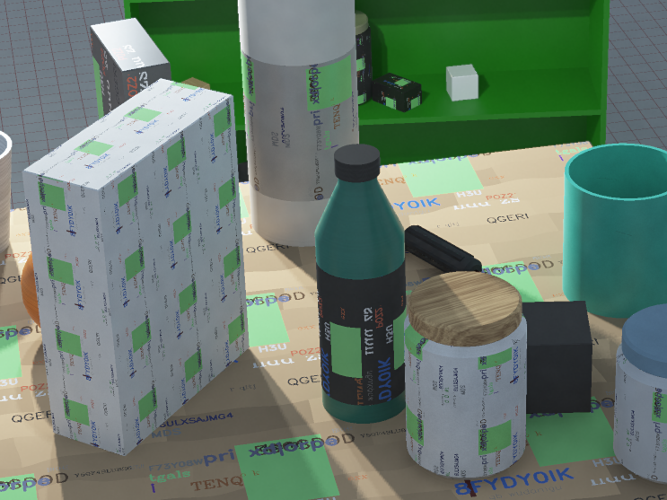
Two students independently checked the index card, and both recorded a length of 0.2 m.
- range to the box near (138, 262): 1.4 m
